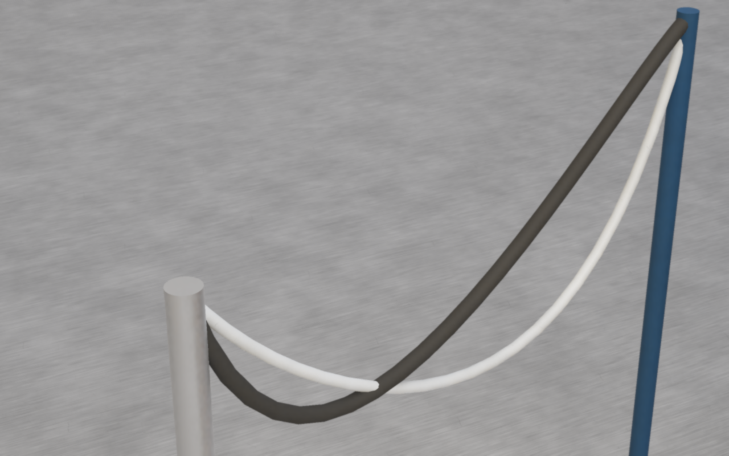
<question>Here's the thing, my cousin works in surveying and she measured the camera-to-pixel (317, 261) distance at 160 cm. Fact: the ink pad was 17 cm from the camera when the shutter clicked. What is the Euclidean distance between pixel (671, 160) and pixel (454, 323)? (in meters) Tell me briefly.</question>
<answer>0.234 m</answer>
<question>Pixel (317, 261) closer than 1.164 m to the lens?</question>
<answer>No.</answer>
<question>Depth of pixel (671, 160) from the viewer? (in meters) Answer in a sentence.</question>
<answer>It's 0.978 m away.</answer>
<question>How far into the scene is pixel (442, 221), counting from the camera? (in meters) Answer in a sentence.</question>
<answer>The depth is 1.7 m.</answer>
